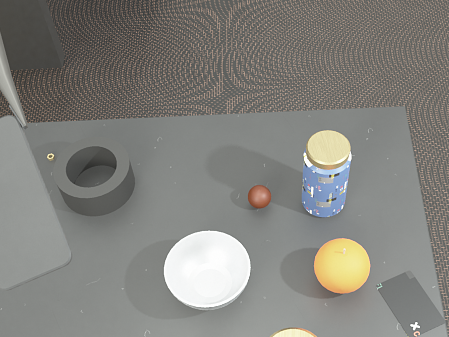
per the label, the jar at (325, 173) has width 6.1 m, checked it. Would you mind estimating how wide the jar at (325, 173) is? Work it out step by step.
6.1 m can't be right, so I'll go by the picture.
Distance from the camera ~ 92.8 cm
Edges: (302, 172), (348, 175)
Span in the image = sqrt((348 - 302)**2 + (175 - 172)**2) = 46 px
Focal length ~ 690 px
Physical span = distance from the camera * span in the image / focal length = 92.8 * 46 / 690 = 6.2 cm
